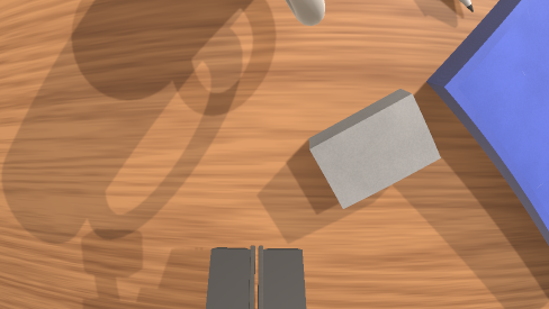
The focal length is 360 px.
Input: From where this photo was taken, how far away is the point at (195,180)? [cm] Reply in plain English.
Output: Along the camera's viewing axis, the point at (195,180) is 19.8cm out.
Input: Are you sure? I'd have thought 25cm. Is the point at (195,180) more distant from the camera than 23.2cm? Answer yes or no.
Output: No
